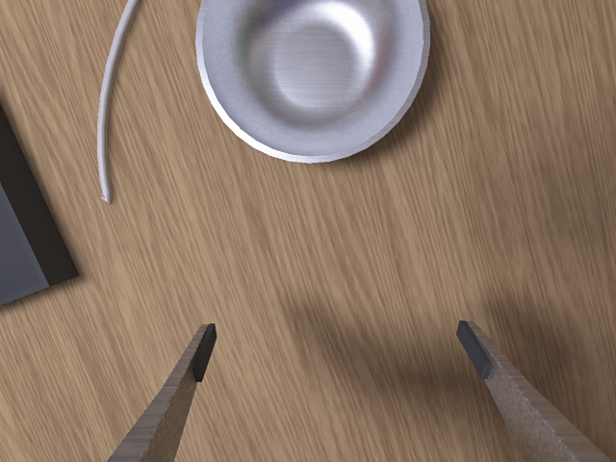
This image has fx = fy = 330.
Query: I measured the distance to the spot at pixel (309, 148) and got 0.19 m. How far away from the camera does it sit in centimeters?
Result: 19 centimetres
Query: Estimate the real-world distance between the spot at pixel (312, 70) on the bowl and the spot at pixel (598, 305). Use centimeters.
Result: 23.4 centimetres
